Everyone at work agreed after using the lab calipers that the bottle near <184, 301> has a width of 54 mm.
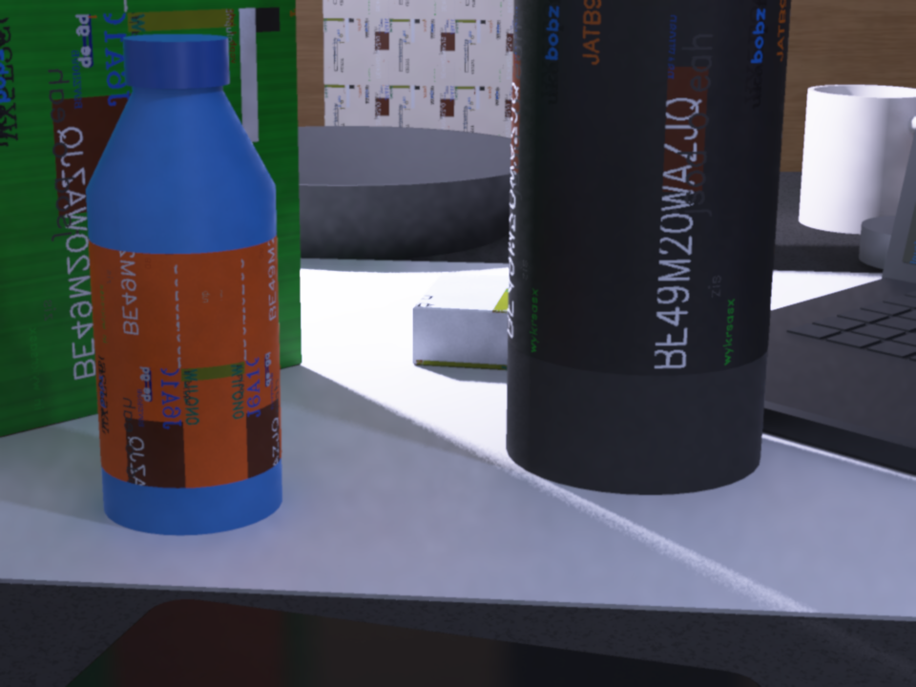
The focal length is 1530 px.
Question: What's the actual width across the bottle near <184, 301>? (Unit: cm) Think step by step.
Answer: True size: about 5.4 cm (as stated)
No estimate is needed, so the answer is 5.4 cm.
